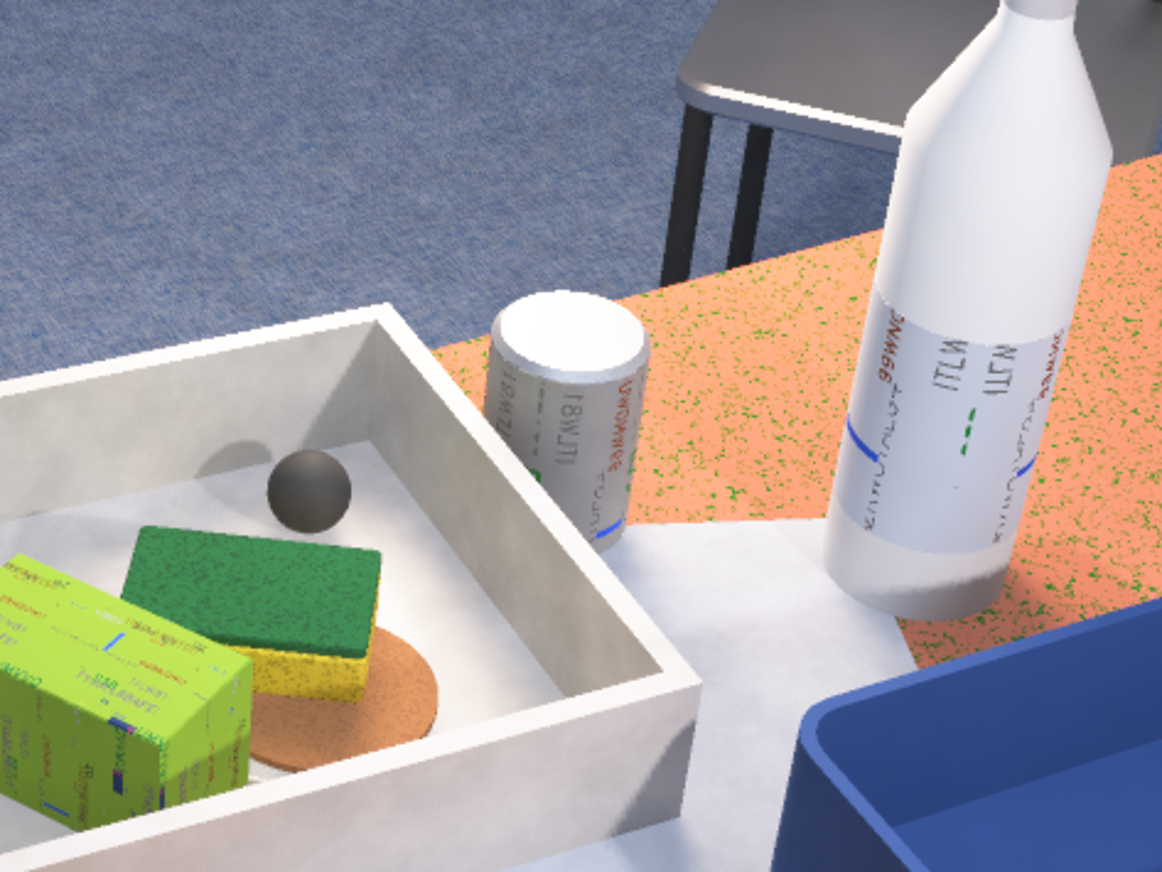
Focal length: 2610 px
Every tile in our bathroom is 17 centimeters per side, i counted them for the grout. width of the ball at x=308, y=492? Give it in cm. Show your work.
Distance ≈ 121.3 cm
Edges: (269, 491), (350, 491)
Size in the image = 350 − 269 = 81 px
Real size = distance × size in the image / focal length = 121.3 × 81 / 2610 = 3.8 cm
